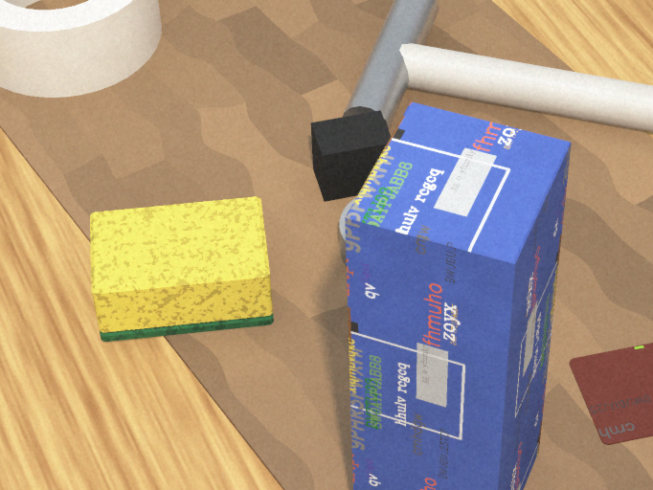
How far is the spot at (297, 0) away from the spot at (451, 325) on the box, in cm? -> 43.1cm.
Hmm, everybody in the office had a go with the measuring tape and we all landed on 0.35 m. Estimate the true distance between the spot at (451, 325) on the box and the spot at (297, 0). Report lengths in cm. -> 35cm.
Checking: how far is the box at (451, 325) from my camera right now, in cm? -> 51.6cm.
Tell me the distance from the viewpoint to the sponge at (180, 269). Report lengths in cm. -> 66.5cm.
